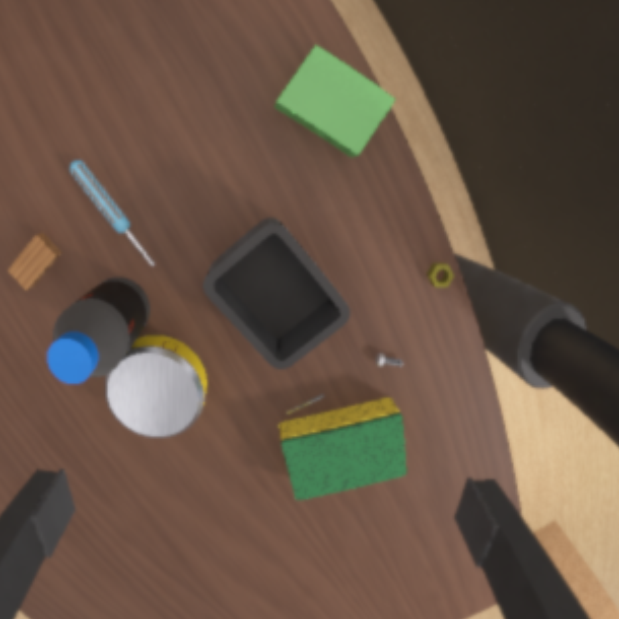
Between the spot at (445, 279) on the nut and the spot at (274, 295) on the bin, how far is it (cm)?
14.7cm.
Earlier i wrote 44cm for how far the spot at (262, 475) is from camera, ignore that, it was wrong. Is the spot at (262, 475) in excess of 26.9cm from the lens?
Yes.
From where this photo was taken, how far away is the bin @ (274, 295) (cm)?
35.8cm.
